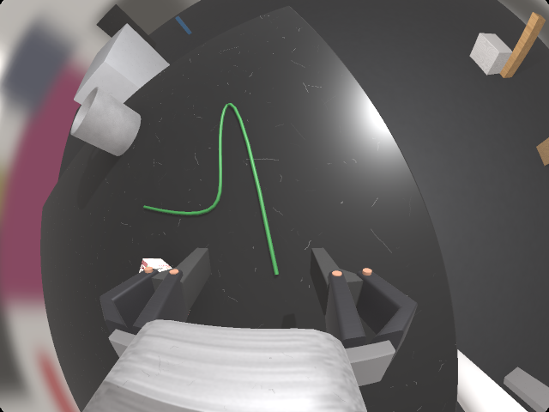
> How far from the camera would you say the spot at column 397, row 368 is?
The scene depth at the spot at column 397, row 368 is 13.2 cm.
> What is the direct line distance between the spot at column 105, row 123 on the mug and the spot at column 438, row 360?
As the crow flies, the spot at column 105, row 123 on the mug to the spot at column 438, row 360 is 52.3 cm.
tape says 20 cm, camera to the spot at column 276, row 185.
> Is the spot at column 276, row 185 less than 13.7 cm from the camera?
No.
